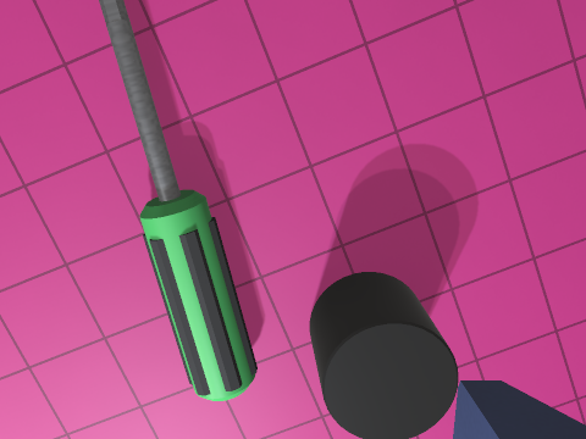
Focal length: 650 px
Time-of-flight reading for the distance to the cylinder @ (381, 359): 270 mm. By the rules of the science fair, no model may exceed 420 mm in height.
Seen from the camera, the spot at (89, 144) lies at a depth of 295 mm.
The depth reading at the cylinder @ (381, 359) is 270 mm.
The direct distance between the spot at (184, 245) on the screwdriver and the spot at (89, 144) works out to 68 mm.
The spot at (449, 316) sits 331 mm from the camera.
